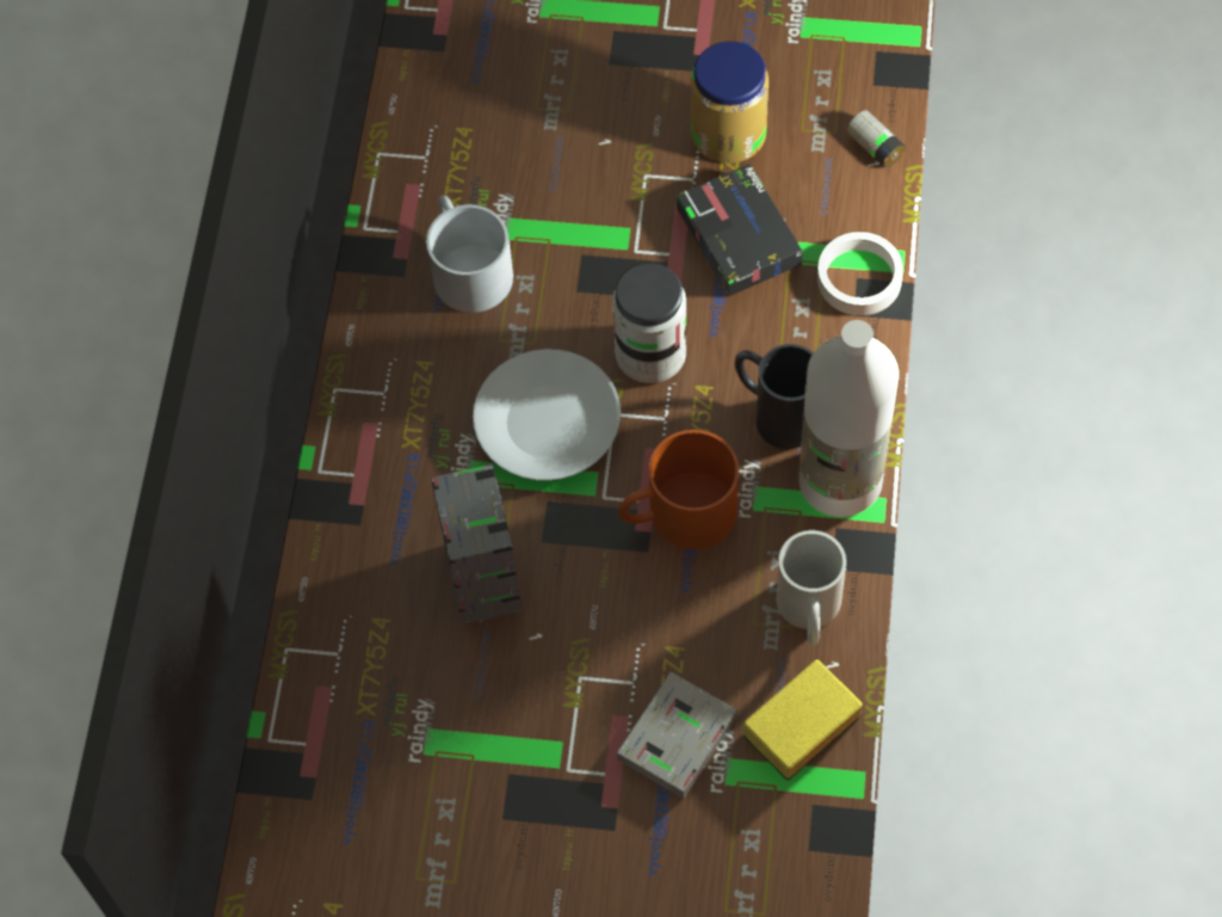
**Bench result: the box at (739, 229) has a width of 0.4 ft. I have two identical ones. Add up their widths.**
0.8 ft.

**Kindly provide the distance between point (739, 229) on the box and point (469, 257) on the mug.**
About 1.2 ft.

